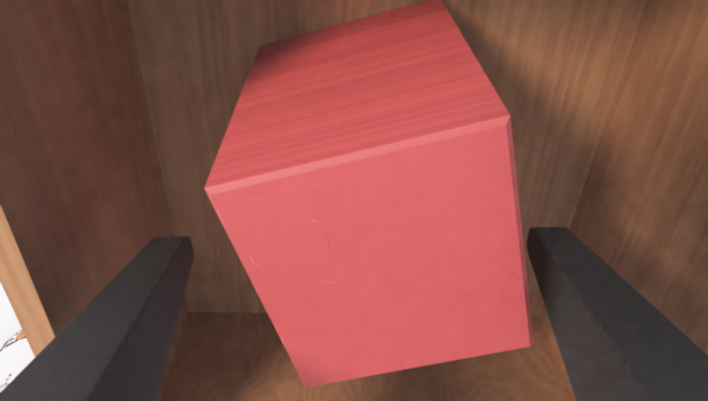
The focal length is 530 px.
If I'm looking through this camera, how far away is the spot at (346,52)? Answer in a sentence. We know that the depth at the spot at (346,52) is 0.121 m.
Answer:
I'll go with the given 0.121 m.
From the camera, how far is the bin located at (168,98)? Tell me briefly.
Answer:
Depth: 0.152 m.
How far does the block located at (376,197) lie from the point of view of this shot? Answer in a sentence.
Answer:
That's 0.086 m.
